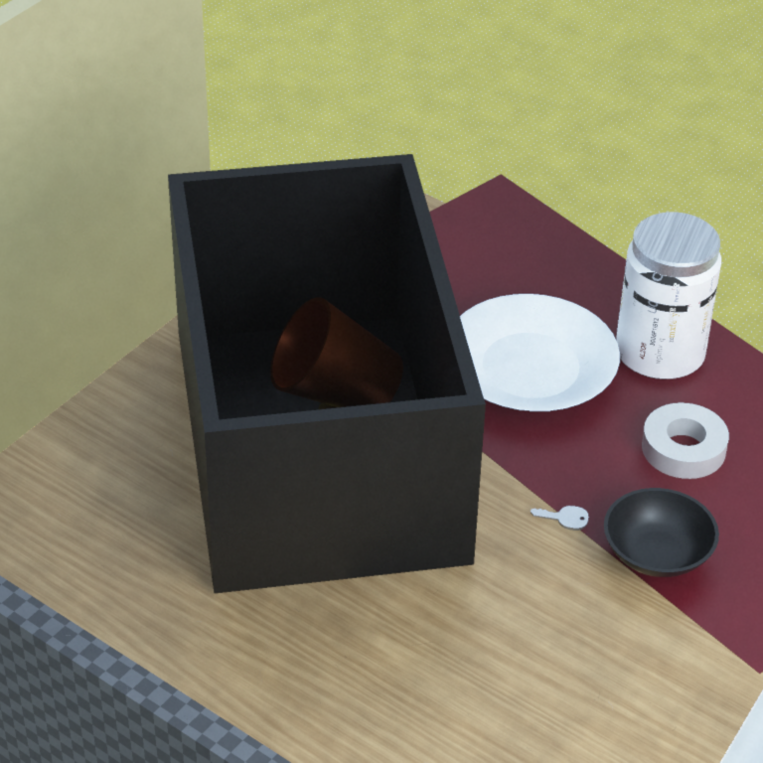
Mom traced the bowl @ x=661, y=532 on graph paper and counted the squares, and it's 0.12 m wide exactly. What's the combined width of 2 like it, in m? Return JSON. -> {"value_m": 0.24}
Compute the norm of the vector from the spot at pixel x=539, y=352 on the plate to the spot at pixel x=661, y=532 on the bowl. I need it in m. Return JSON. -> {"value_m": 0.31}
